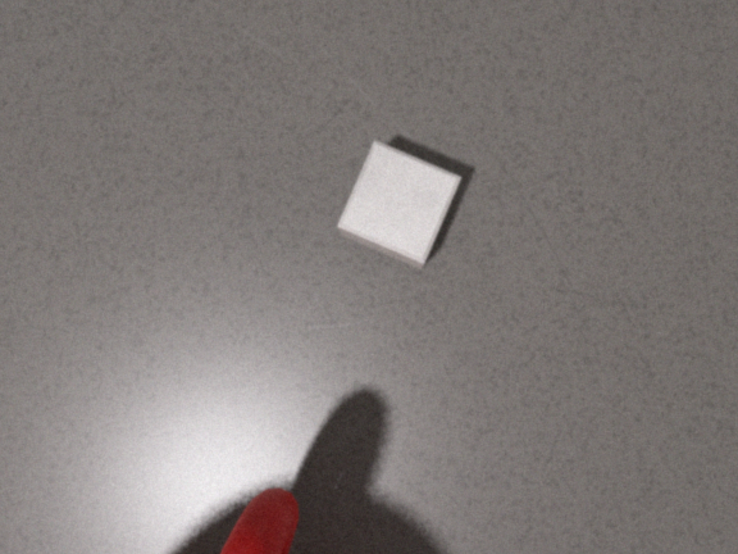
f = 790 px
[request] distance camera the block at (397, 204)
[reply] about 7.7 inches
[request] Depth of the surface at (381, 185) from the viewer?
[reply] about 7.7 inches
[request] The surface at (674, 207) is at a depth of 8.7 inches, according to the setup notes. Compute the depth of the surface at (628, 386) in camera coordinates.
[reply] about 8.6 inches
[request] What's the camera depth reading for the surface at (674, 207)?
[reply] 8.7 inches
